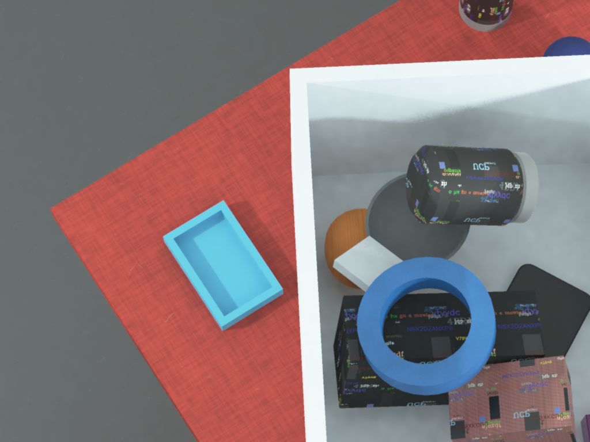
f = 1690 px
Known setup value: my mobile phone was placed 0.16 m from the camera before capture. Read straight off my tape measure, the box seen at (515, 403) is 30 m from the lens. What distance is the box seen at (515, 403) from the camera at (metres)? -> Roughly 1.41 m. The 30 m figure must have the wrong number or unit.
